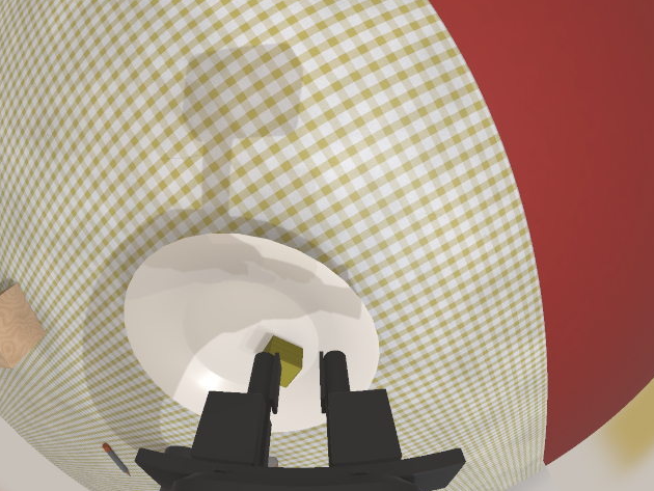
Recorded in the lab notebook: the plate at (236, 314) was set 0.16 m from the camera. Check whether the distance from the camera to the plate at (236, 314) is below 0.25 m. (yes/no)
Yes
